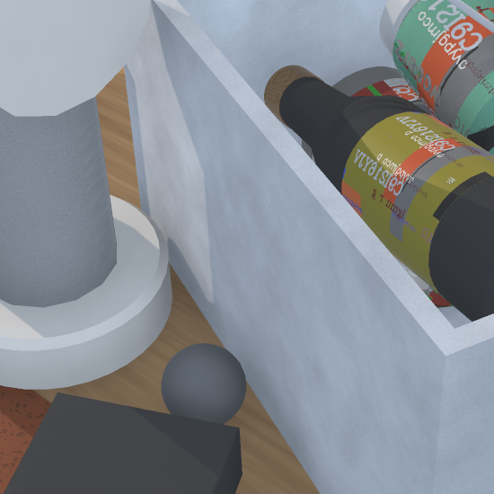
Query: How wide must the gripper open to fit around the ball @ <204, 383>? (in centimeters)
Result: 3.8 centimetres
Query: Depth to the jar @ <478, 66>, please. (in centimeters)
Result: 58.3 centimetres
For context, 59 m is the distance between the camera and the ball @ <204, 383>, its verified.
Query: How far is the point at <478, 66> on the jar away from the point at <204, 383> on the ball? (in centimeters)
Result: 18.8 centimetres
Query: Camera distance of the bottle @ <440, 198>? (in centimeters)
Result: 52.4 centimetres
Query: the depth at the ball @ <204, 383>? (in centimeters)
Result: That 59 m doesn't fit this picture. I'd estimate 59.4 centimetres.
